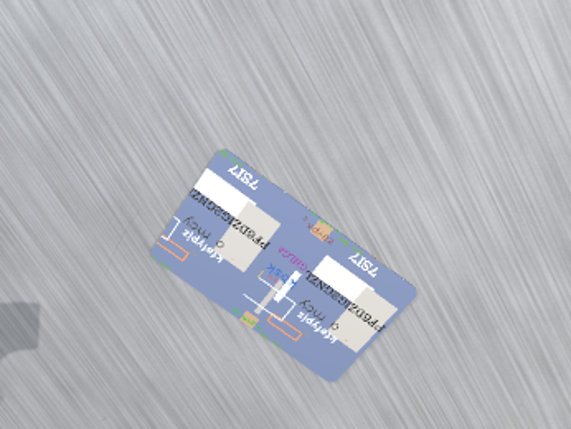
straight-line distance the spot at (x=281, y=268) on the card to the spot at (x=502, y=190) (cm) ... 8.2
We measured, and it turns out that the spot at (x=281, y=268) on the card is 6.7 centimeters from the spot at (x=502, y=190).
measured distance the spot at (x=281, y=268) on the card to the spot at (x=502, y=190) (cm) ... 6.7
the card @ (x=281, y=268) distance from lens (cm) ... 22
